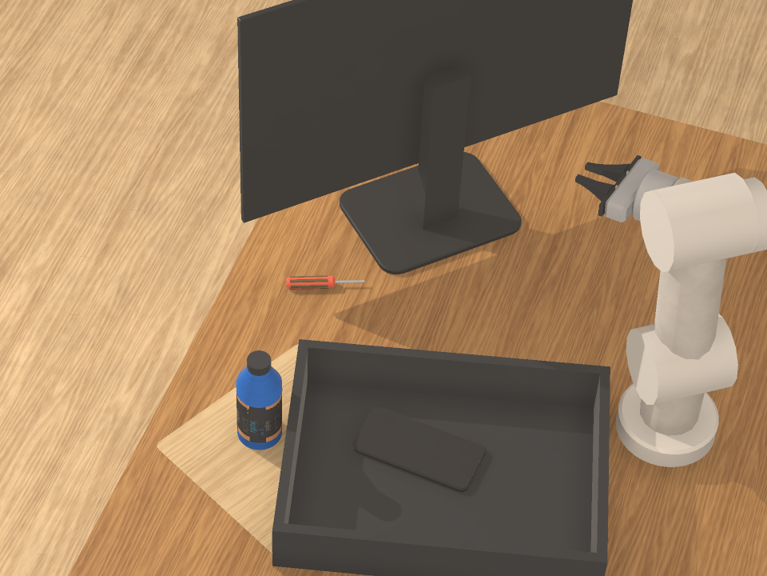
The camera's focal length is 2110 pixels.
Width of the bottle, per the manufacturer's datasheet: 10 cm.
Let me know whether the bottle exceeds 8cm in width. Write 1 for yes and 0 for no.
1
